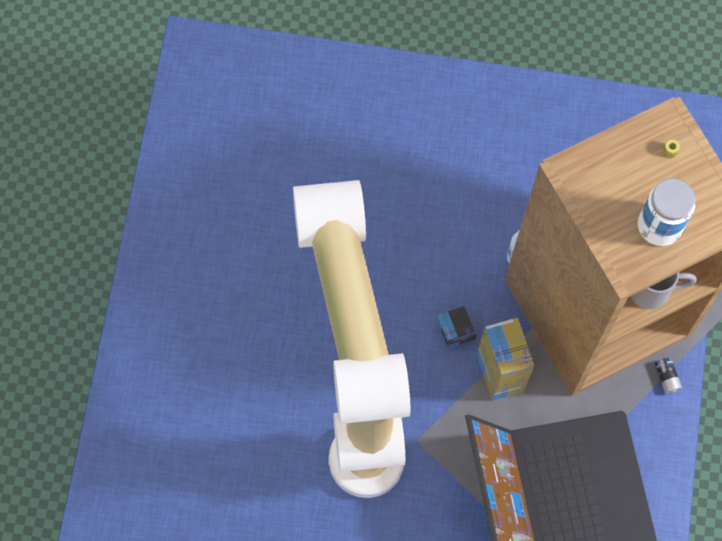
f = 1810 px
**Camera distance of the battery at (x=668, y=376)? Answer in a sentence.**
The battery at (x=668, y=376) sits 3.34m from the camera.

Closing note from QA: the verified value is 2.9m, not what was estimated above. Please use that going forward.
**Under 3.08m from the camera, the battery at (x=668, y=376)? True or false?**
True.

